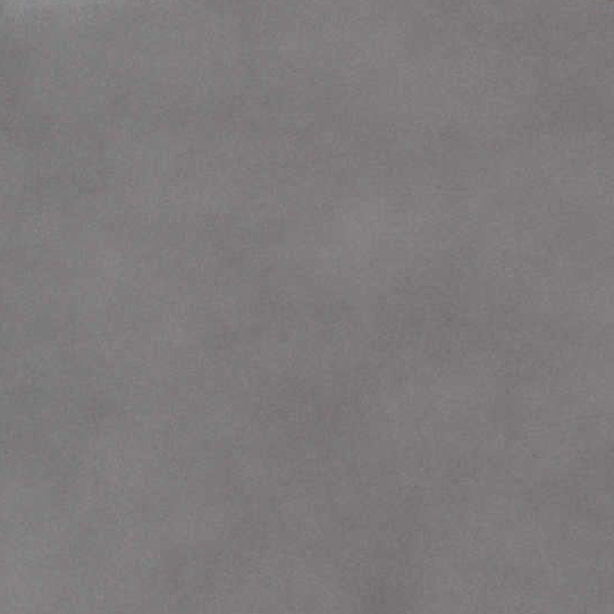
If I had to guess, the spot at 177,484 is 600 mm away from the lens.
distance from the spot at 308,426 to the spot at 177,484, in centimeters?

4

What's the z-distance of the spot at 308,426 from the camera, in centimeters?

81.5

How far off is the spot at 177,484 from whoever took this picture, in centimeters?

81.4

